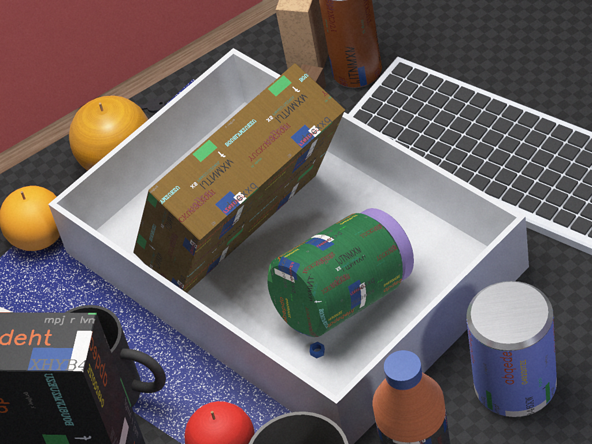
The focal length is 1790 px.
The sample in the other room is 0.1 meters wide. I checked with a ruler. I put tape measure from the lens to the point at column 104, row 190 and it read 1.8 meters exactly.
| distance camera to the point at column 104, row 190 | 1.8 meters. |
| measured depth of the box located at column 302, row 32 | 1.9 meters. |
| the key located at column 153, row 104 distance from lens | 1.9 meters. |
